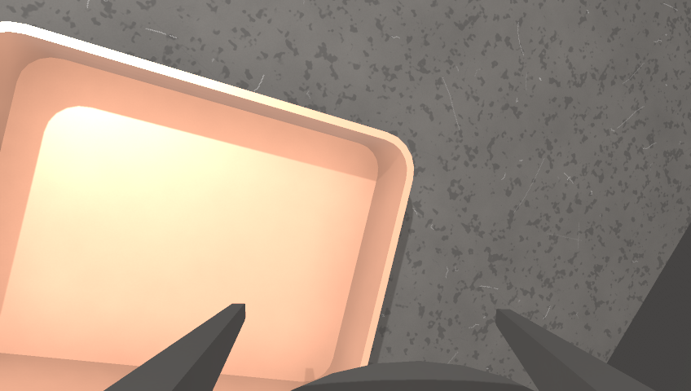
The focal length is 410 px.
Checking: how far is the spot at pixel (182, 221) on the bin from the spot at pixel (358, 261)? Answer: about 0.118 m
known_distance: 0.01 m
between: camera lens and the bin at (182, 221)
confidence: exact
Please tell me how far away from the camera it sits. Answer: About 0.255 m, going by the photo. Is 0.01 m a typo?
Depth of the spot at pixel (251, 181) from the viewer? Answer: about 0.265 m
